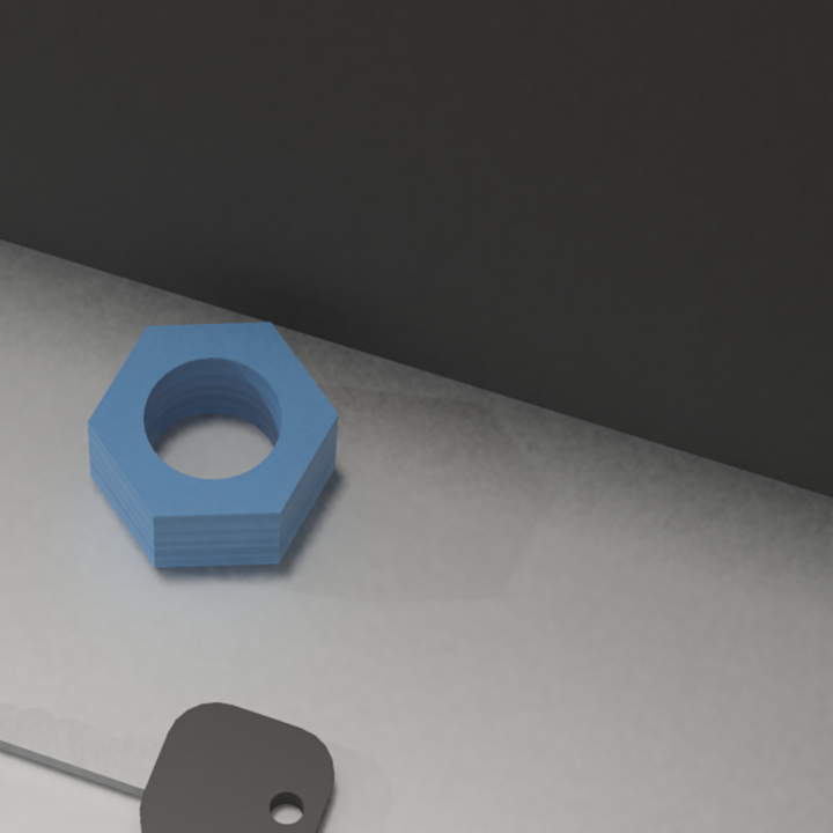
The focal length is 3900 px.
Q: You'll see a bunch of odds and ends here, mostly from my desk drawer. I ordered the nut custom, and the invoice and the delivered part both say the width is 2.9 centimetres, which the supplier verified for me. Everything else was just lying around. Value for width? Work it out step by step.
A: Physical size = 2.9 cm (your figure)
No estimate is needed, so the answer is 2.9 cm.
